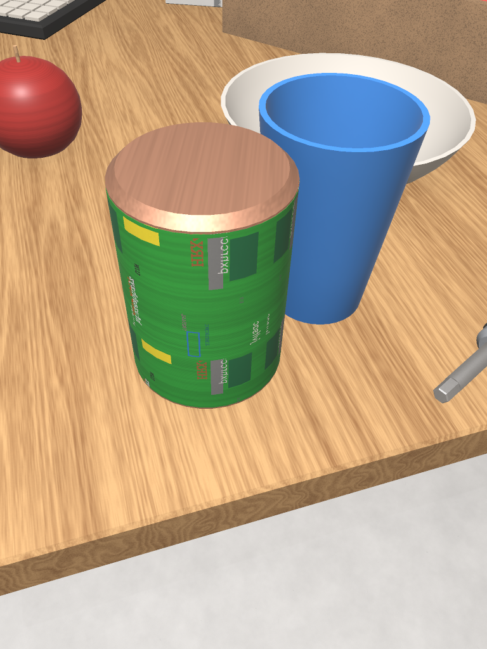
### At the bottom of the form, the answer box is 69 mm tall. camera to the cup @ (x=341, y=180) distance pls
I'd estimate 238 mm.

